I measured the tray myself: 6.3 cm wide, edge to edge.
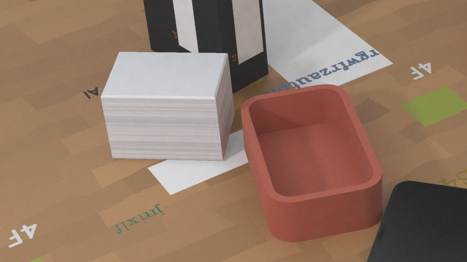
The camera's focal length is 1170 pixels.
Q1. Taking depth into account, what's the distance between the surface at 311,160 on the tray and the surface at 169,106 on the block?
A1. approximately 8.1 cm

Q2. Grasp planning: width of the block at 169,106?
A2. approximately 7.4 cm

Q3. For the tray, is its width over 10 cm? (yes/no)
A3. no

